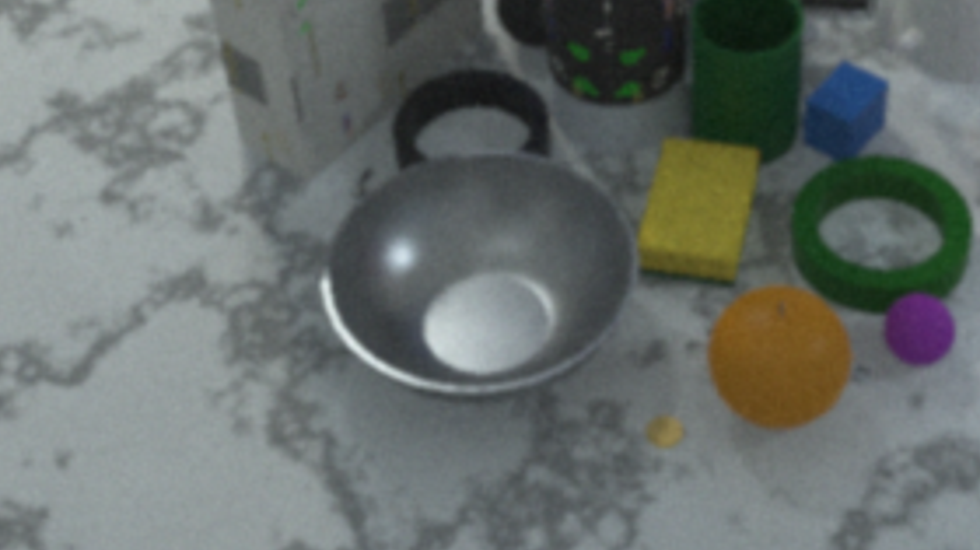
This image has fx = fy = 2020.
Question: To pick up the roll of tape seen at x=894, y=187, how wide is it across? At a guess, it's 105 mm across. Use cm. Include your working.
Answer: Distance from the camera ≈ 117.2 cm
Endpoints: (792, 234), (971, 234)
Size in the image = 971 - 792 = 179 px
Physical size = distance from the camera × size in the image / focal length = 117.2 × 179 / 2020 = 10.4 cm
